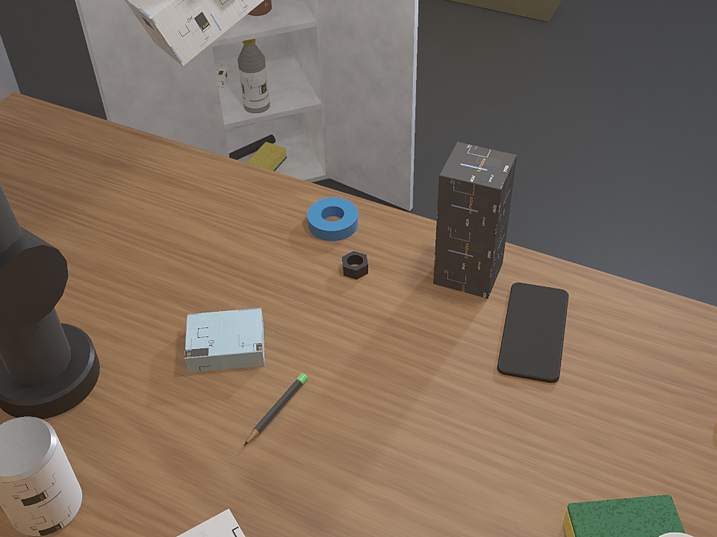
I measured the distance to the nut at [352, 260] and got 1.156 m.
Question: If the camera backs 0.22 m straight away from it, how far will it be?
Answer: That would be 1.376 m.

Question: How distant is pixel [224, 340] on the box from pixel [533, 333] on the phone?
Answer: Straight line: 0.369 m.

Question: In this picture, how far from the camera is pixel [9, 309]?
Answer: The camera is 0.873 m from pixel [9, 309].

